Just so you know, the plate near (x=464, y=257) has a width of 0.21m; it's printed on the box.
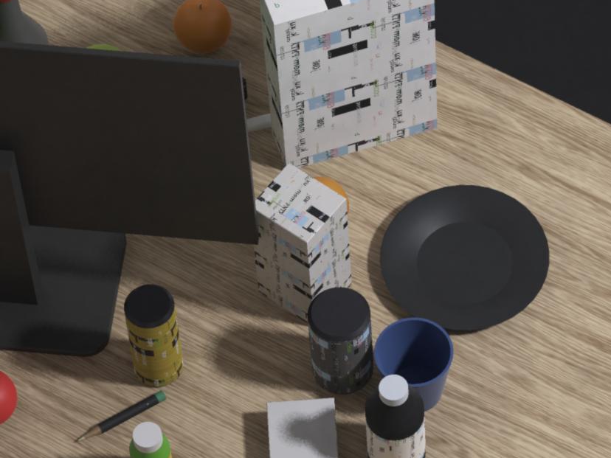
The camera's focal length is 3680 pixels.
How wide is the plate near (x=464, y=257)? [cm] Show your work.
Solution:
True size = 21.0 cm, as given
So the width is 21.0 cm.
